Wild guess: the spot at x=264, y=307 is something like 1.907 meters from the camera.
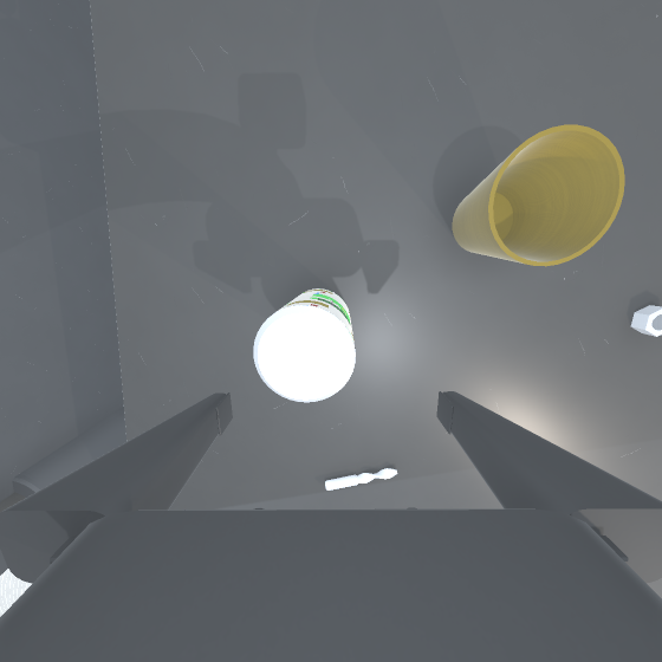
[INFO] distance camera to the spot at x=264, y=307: 0.279 meters
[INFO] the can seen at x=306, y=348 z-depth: 0.159 meters
